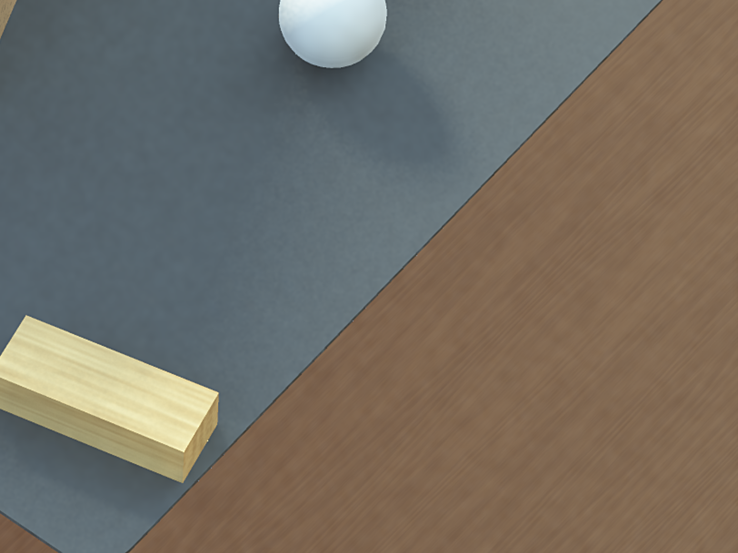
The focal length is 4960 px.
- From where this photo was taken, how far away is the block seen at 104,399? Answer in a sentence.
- The block seen at 104,399 sits about 1.9 meters away.
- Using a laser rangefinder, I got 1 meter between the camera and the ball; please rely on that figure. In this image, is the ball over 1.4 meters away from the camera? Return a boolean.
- false
